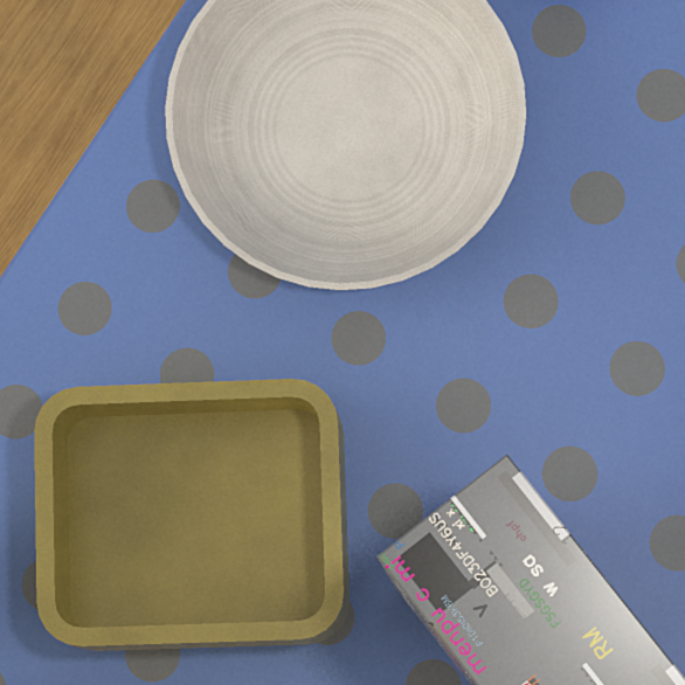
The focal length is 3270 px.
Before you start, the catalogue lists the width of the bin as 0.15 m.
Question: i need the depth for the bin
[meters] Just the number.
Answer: 1.63

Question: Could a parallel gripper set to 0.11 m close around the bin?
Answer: nope

